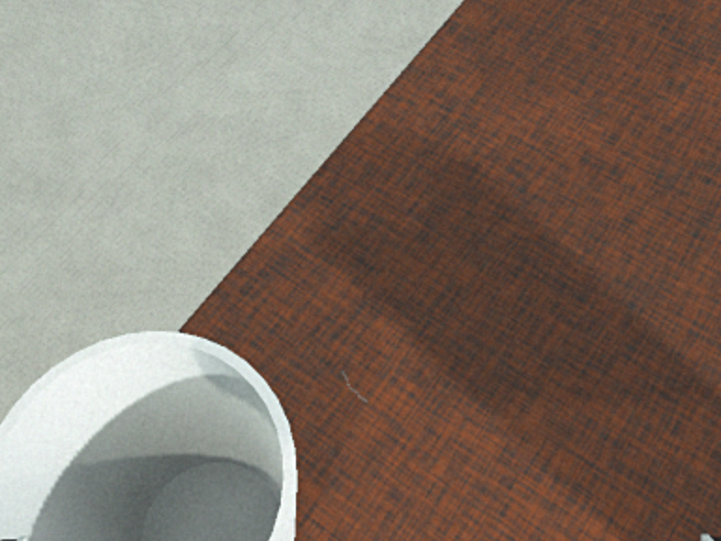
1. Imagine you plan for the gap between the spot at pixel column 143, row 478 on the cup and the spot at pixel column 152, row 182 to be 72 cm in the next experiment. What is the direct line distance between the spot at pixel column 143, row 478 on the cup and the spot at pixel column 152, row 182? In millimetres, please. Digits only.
863
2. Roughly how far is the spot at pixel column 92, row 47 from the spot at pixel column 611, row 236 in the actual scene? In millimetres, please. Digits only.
1078
